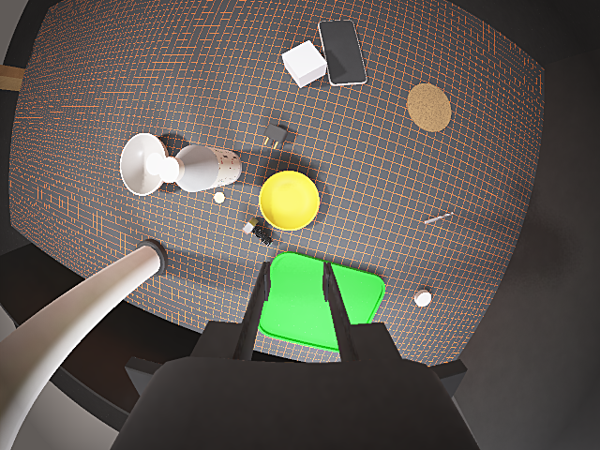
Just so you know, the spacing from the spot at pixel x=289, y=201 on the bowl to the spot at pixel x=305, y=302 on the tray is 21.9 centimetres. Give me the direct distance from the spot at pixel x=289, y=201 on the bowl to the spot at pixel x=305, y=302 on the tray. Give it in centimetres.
The distance from the spot at pixel x=289, y=201 on the bowl to the spot at pixel x=305, y=302 on the tray is 21.9 centimetres.

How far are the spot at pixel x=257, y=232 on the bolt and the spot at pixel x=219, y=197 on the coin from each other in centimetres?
The 3D distance between the spot at pixel x=257, y=232 on the bolt and the spot at pixel x=219, y=197 on the coin comes to 10.3 centimetres.

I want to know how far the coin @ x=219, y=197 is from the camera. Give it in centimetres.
Relative to the camera, the coin @ x=219, y=197 sits at a depth of 46.2 centimetres.

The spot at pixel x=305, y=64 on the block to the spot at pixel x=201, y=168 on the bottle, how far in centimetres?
Going straight from the spot at pixel x=305, y=64 on the block to the spot at pixel x=201, y=168 on the bottle covers 24.5 centimetres.

